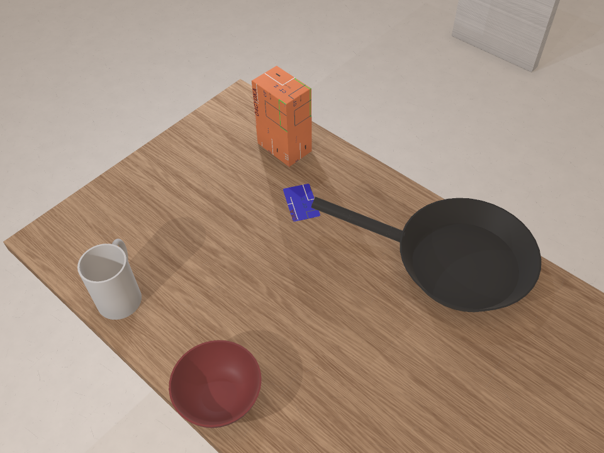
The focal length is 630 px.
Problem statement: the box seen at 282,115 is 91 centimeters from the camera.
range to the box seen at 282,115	91 centimeters.
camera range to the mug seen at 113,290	77.4 centimeters.
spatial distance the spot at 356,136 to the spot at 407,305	110.9 centimeters.
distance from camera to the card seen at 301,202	94 centimeters.
